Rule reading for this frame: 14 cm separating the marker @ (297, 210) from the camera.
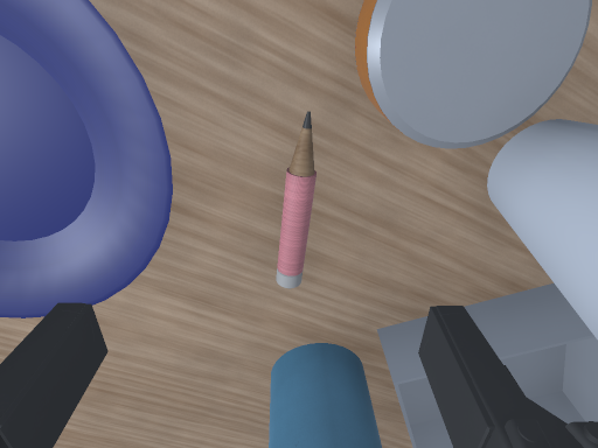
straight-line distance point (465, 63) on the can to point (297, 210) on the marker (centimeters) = 7.4
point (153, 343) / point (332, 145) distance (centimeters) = 14
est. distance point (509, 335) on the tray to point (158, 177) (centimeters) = 16.7
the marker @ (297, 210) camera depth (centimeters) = 14
